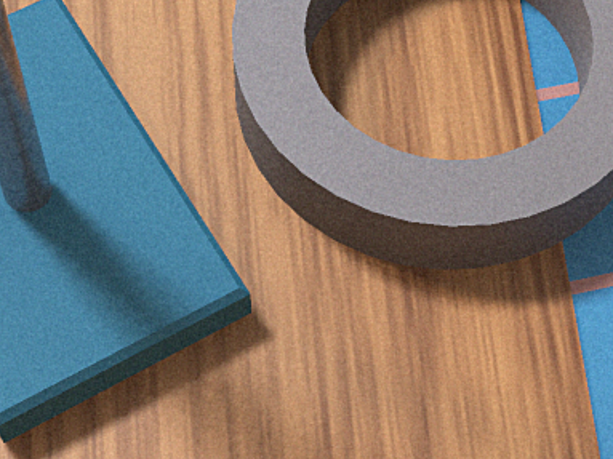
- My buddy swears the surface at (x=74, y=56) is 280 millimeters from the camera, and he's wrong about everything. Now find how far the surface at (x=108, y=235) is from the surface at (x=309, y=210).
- Straight-line distance, the surface at (x=309, y=210) to the surface at (x=108, y=235): 52 millimeters.
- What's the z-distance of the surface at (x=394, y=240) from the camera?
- The distance from the camera to the surface at (x=394, y=240) is 423 millimeters.
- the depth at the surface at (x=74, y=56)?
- The depth of the surface at (x=74, y=56) is 445 millimeters.
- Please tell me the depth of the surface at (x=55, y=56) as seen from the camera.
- The surface at (x=55, y=56) is at a depth of 445 millimeters.
